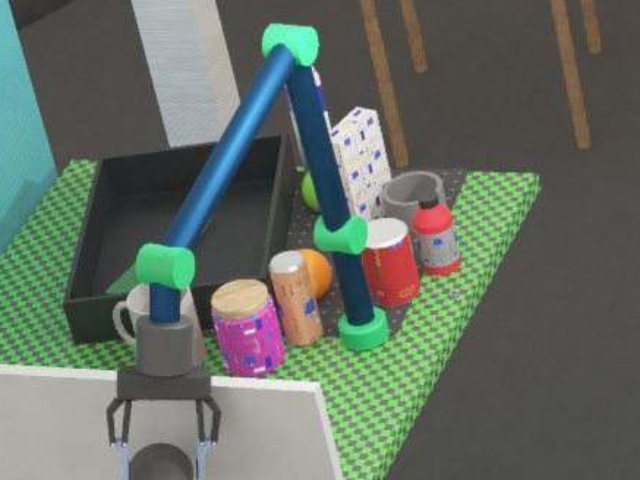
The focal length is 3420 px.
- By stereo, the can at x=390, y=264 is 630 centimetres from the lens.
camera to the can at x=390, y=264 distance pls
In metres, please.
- 6.3 metres
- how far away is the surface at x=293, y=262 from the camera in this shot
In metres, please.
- 6.23 metres
